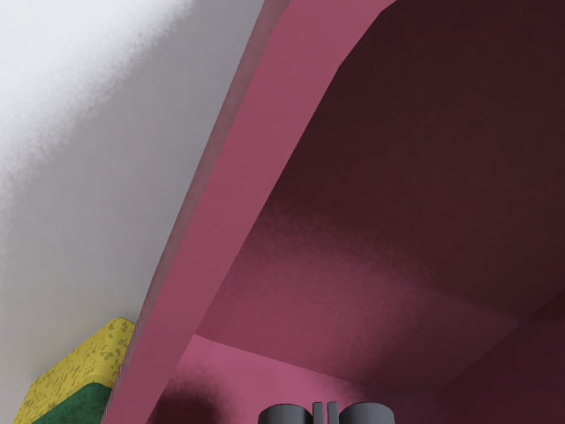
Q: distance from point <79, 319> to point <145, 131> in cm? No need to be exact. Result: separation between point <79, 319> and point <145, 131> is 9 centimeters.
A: 9 centimeters
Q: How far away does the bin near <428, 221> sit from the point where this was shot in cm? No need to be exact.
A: 14 centimeters
